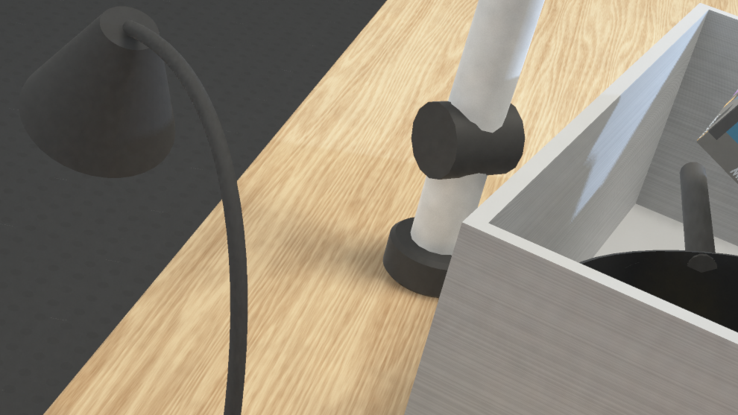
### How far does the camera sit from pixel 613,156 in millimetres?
About 1032 millimeters.

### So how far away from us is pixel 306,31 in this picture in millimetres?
About 3762 millimeters.

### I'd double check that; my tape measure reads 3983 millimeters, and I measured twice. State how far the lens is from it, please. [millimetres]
3983 millimeters.

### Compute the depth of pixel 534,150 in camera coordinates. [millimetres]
About 1441 millimeters.

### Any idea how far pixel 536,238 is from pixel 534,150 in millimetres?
About 534 millimeters.

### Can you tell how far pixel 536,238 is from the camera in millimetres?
About 919 millimeters.

